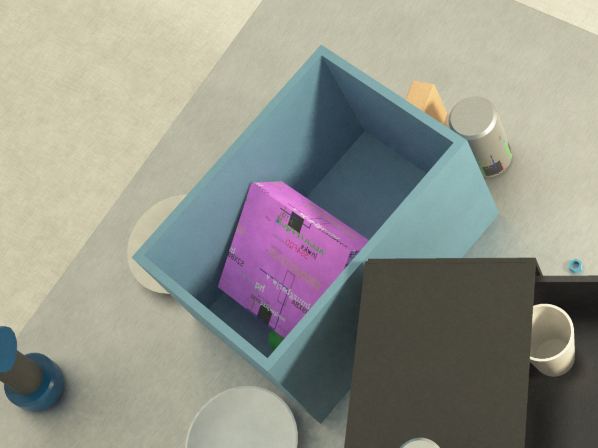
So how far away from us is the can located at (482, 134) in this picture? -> About 189 cm.
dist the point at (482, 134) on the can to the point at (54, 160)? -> About 145 cm.
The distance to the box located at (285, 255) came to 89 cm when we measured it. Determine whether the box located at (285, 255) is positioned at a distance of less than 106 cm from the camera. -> Yep.
